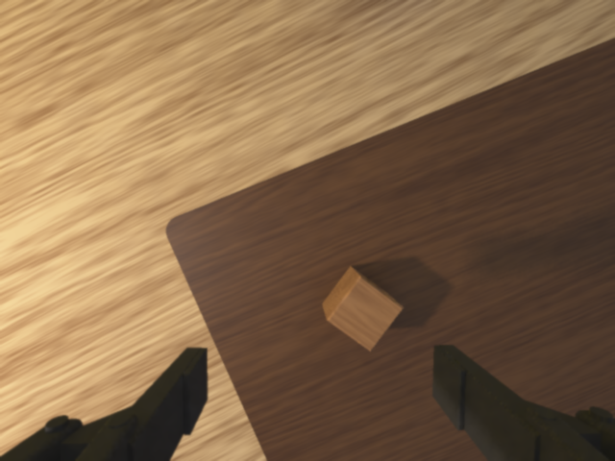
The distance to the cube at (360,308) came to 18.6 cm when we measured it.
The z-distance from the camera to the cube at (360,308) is 18.6 cm.
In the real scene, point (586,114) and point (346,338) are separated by 24.5 cm, point to point.
